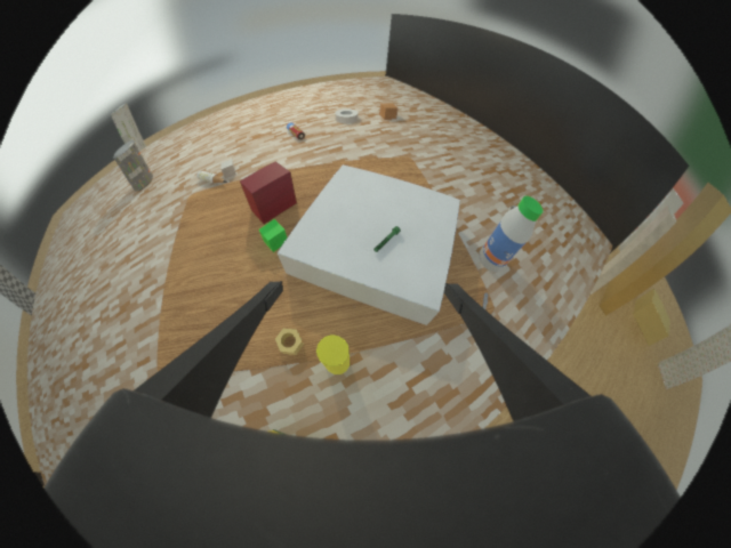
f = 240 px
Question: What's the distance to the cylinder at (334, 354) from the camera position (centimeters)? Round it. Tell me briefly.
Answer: It's 19 cm away.

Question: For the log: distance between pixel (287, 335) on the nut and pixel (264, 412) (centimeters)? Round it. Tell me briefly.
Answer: Roughly 9 cm.

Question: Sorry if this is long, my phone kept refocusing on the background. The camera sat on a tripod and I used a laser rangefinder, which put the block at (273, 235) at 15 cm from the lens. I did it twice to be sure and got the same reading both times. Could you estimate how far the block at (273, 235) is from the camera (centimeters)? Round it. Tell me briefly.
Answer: Using the given value, 15 cm.

